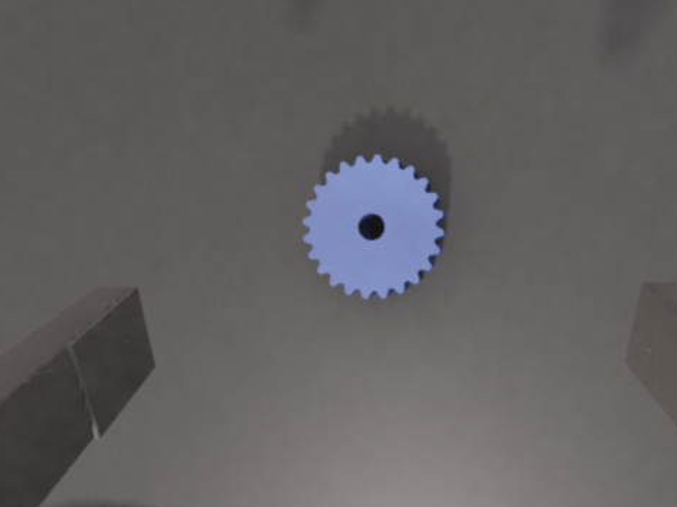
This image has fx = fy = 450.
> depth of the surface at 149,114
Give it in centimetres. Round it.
Around 20cm
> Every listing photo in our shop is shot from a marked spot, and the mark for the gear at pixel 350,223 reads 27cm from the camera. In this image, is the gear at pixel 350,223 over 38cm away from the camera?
No
